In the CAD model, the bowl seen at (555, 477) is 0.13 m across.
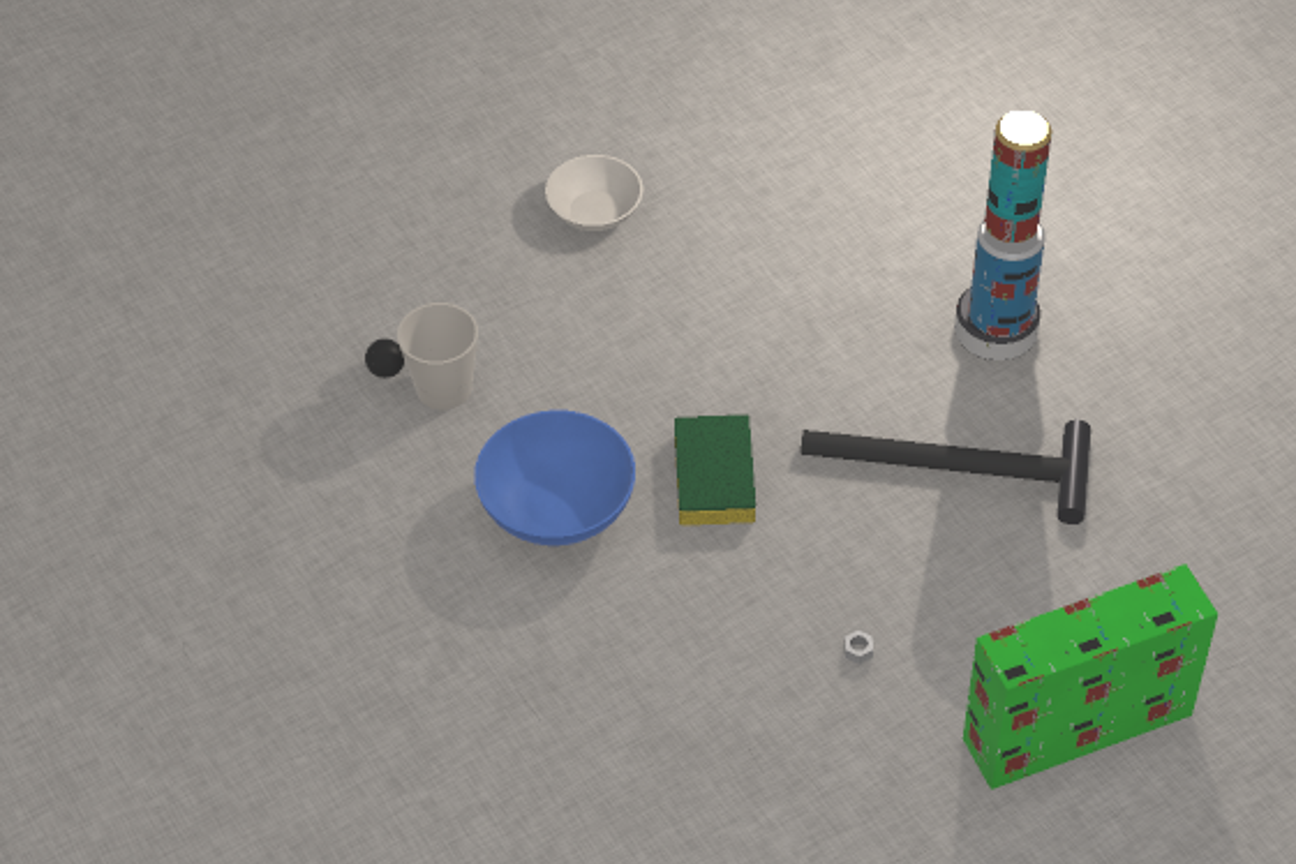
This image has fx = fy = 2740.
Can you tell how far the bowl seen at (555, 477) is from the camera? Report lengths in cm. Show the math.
Physical size = 13.0 cm, as given
Endpoints: (474, 478), (634, 478)
Size in pixels = 634 − 474 = 160 px
Depth = focal length × physical size / size in pixels = 2740 × 13.0 / 160 = 222.6 cm
